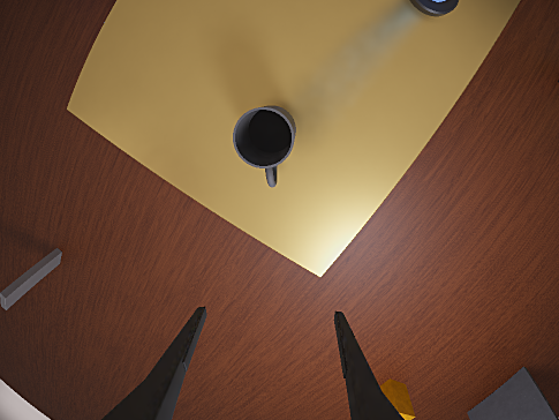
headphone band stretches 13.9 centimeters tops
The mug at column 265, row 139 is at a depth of 45.9 centimeters.
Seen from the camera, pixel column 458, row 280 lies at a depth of 129 centimeters.
